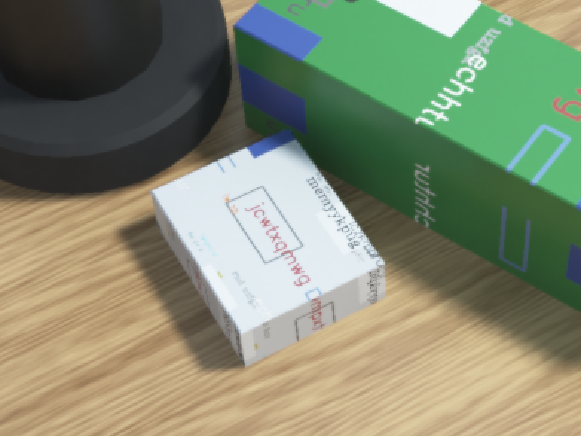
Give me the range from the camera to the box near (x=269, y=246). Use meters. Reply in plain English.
0.696 m.

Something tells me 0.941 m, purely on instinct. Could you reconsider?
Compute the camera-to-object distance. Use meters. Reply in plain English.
The depth is 0.696 m.

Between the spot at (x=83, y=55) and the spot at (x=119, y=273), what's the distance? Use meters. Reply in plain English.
That's roughly 0.095 m.

